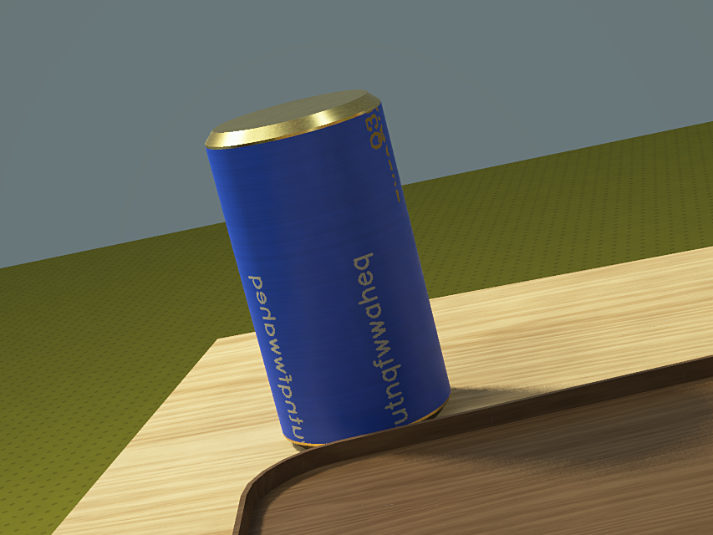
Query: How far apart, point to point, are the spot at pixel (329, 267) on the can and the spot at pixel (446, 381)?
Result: The straight-line distance between the spot at pixel (329, 267) on the can and the spot at pixel (446, 381) is 0.071 m.
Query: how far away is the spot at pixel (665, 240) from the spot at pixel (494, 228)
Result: Going straight from the spot at pixel (494, 228) to the spot at pixel (665, 240) covers 0.67 m.
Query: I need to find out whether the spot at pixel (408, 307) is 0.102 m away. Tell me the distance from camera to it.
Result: The depth of the spot at pixel (408, 307) is 0.547 m.
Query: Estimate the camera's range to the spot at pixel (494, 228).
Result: In camera coordinates, the spot at pixel (494, 228) has a depth of 4.207 m.
